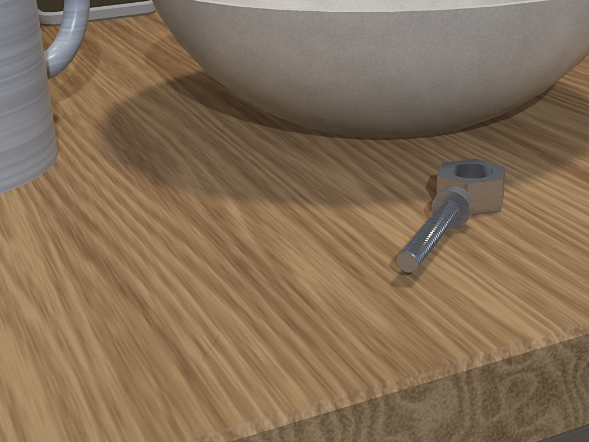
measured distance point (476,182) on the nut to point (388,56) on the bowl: 5 cm
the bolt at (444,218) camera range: 26 cm
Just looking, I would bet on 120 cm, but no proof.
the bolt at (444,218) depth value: 26 cm
